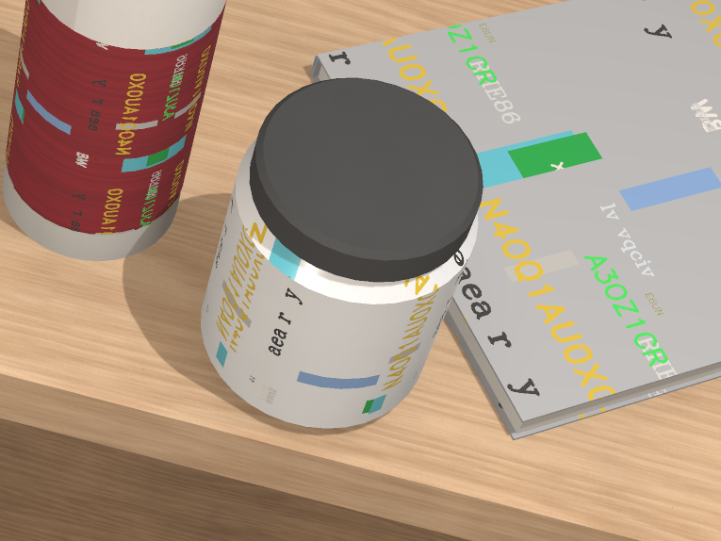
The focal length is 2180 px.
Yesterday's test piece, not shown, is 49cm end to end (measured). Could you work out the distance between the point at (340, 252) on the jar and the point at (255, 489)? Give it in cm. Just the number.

80.4

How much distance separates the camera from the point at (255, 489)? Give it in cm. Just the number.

142.3

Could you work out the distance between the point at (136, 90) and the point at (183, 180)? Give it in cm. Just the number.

7.6

